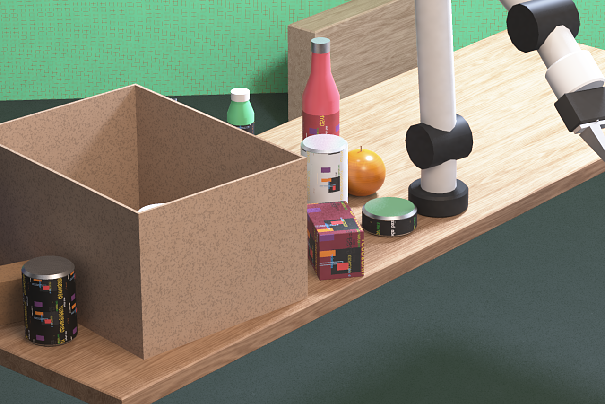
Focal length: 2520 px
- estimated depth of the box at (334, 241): 3.69 m
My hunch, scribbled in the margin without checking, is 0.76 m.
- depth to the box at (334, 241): 3.69 m
